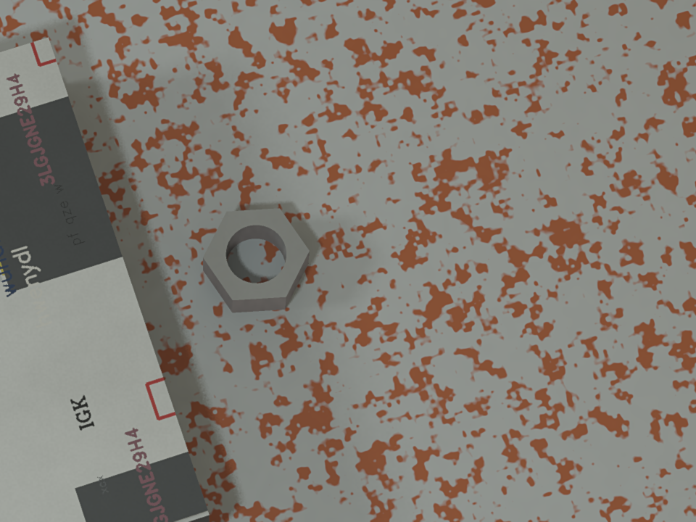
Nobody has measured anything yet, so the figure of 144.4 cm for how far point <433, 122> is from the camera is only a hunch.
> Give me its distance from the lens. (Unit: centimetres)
About 105.2 cm.
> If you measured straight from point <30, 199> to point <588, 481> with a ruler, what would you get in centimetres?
About 17.2 cm.
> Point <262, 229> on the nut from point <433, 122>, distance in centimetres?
About 6.1 cm.
